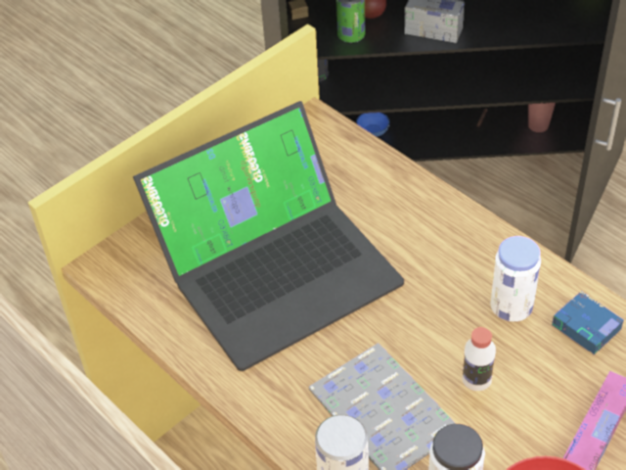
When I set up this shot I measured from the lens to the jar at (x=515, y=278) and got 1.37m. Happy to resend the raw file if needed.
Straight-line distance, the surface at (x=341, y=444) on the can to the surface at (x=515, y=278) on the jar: 0.31m.
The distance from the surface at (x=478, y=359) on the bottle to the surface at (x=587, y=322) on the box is 0.17m.
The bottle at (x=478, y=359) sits 1.32m from the camera.
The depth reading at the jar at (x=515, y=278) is 1.37m.
